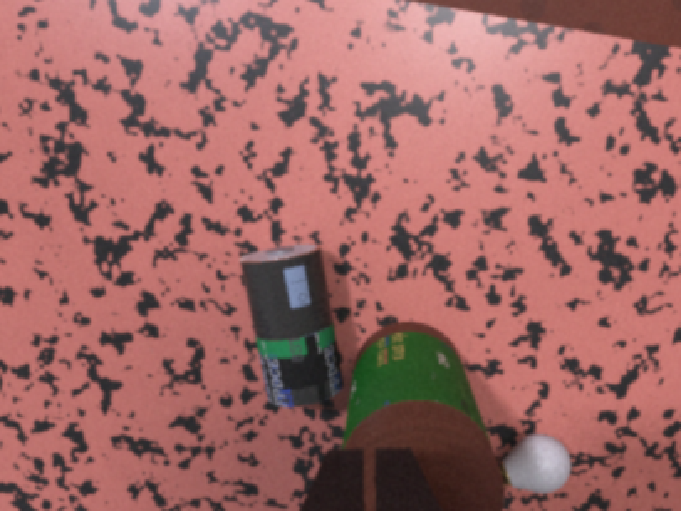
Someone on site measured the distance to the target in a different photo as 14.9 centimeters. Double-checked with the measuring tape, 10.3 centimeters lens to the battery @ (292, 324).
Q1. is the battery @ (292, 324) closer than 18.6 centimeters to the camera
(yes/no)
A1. Yes.

